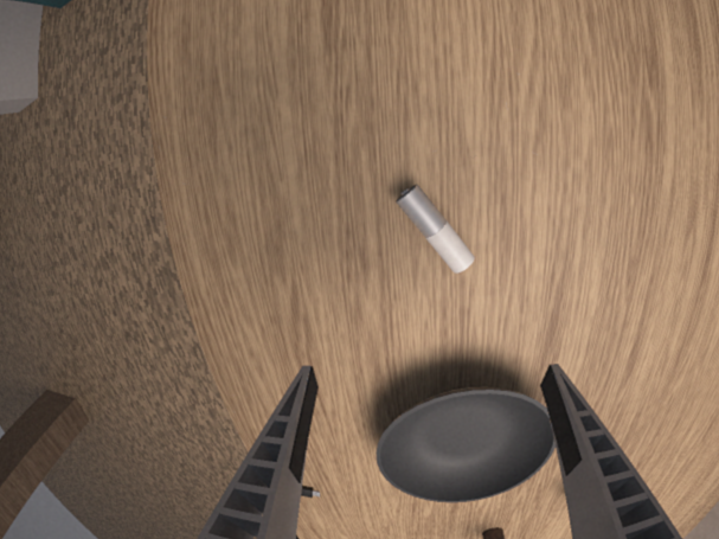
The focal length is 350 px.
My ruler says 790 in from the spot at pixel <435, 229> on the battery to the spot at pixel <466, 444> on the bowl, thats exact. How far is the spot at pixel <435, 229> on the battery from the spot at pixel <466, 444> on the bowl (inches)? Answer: 790 in can't be right. It looks like about 6.9 in.
